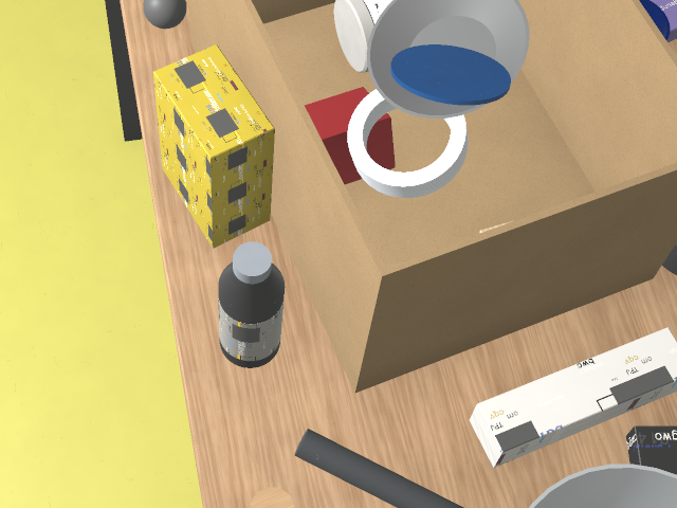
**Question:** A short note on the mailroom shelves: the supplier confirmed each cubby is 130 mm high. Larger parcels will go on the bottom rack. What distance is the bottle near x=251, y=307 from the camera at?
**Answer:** Approximately 972 mm

